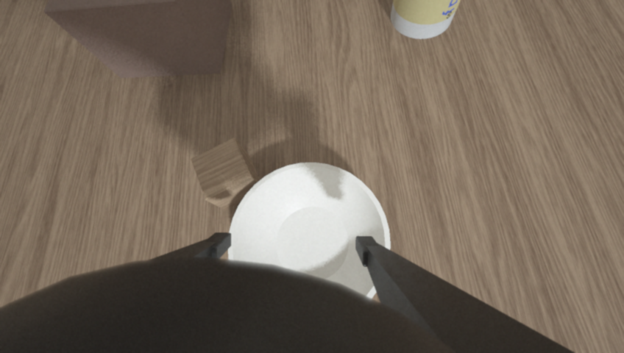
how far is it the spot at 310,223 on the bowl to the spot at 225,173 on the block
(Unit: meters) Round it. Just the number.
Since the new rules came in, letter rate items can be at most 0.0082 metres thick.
0.07

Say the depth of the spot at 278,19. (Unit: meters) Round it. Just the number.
0.27

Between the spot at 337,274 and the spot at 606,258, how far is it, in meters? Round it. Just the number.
0.17

